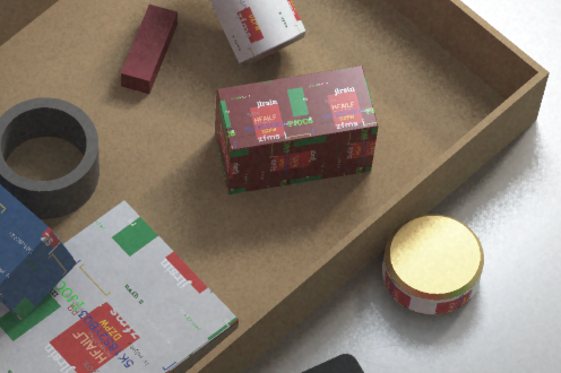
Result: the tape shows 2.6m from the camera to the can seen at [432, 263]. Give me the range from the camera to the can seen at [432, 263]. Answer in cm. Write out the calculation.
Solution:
Distance ~ 260.0 cm (your figure)
There's nothing to calculate: the depth is 260.0 cm.
